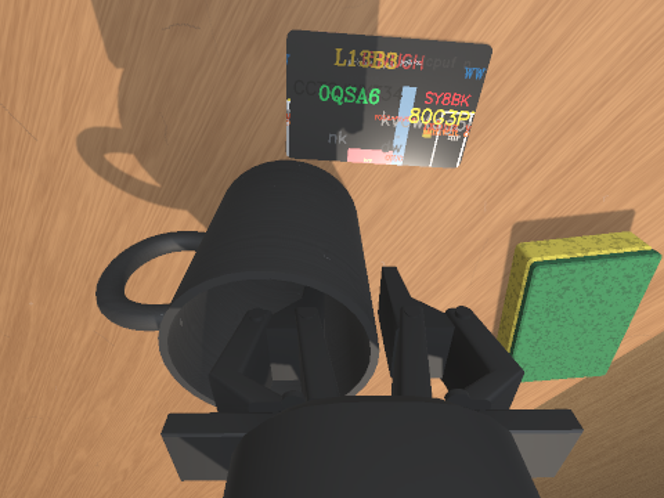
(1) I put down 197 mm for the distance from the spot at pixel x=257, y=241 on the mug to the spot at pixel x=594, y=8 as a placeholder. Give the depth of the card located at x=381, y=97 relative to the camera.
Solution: Around 164 mm
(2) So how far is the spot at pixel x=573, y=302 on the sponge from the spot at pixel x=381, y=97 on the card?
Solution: Around 152 mm
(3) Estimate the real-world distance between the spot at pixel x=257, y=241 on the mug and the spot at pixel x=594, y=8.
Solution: Around 161 mm
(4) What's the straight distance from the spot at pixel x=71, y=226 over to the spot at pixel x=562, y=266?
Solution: Around 261 mm
